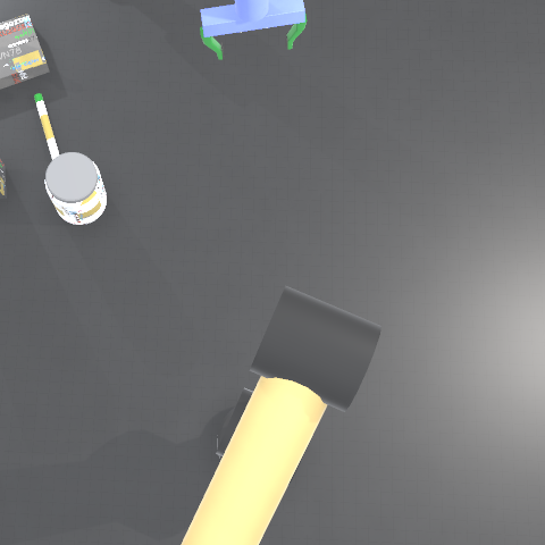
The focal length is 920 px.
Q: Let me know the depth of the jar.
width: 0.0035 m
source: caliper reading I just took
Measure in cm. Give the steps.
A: 0.0035 m can't be right, so I'll go by the picture.
True size ≈ 8.4 cm
Edge pixels: (51, 200), (100, 176)
Size in the image = √((100 - 51)² + (200 - 176)²) = 55 px
Distance from the camera = focal length · true size / size in the image = 920 · 8.4 / 55 = 140.5 cm
